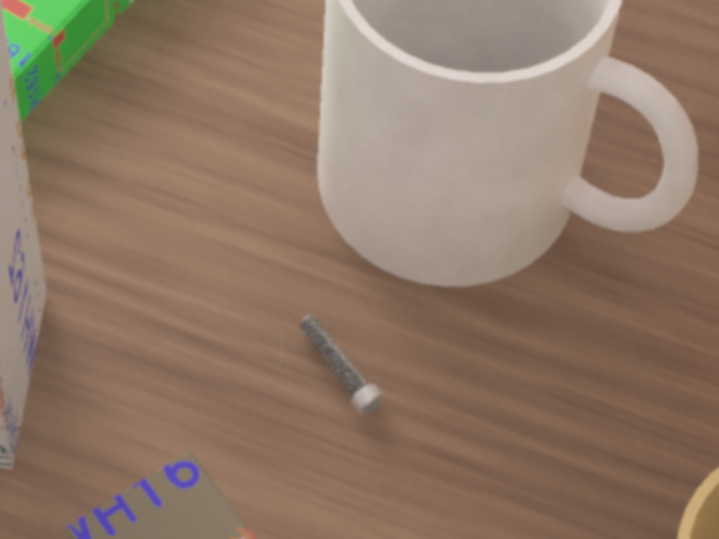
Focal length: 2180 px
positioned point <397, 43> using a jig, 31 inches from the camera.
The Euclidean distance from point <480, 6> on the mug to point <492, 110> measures 4 inches.
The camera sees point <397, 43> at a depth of 31 inches.
